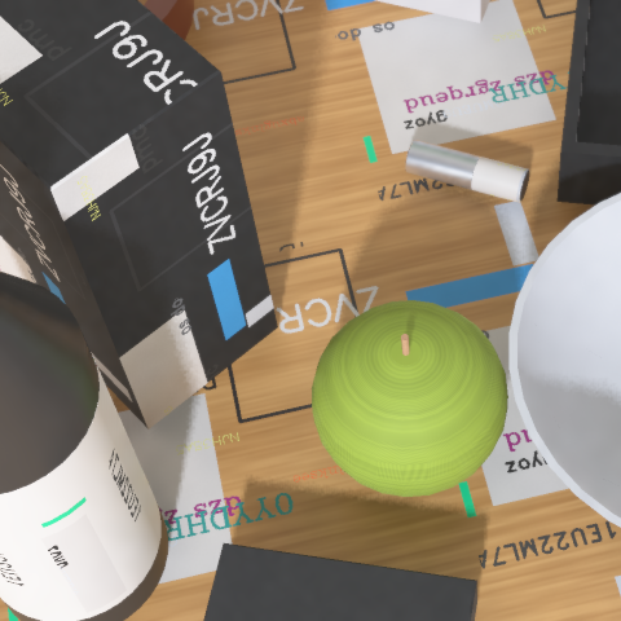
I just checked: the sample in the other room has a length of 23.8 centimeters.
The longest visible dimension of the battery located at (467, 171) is 5.2 centimeters.
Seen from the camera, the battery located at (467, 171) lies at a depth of 61.7 centimeters.
